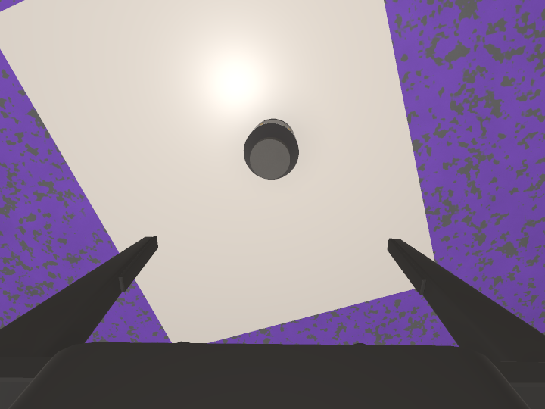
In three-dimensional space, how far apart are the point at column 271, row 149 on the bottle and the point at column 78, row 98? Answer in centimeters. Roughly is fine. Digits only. 22
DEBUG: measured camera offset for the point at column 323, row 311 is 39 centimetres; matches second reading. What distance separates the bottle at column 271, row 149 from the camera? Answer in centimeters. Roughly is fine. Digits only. 22
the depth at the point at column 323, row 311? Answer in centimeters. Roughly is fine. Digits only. 39
